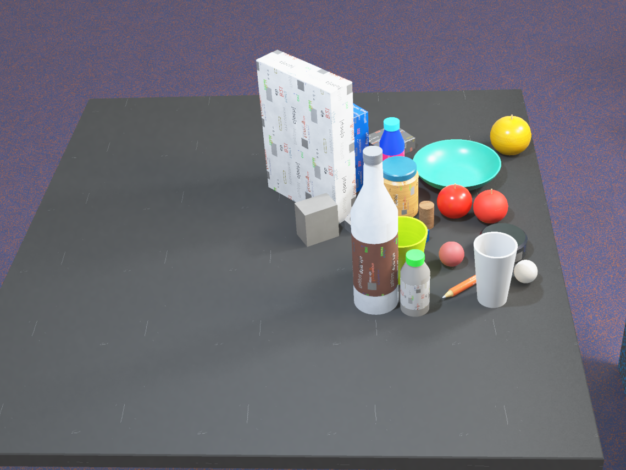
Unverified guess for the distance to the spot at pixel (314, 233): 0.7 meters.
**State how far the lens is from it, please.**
Approx. 1.9 meters.

